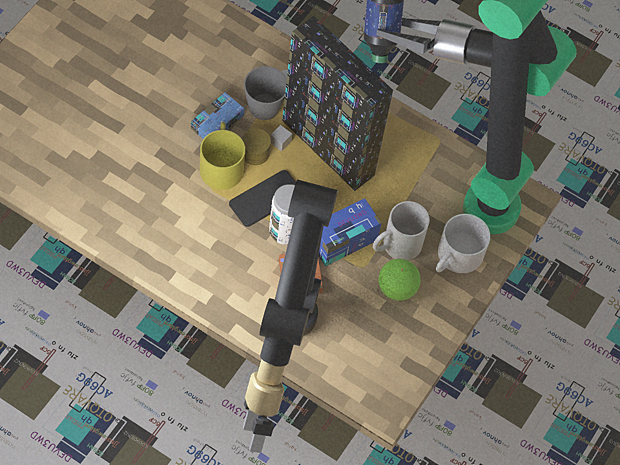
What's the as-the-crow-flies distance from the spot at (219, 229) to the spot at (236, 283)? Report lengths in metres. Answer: It's about 0.12 m.
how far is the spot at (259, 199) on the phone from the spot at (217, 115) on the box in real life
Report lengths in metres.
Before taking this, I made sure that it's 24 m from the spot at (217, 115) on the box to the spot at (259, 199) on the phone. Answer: It looks closer to 0.2 m, so I'd double-check that 24 m.
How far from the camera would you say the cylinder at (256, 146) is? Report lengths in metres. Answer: It's about 3.31 m away.
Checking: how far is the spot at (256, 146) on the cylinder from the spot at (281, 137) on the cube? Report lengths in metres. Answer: They're about 0.06 m apart.
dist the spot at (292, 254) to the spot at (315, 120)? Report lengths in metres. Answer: Just about 0.58 m.
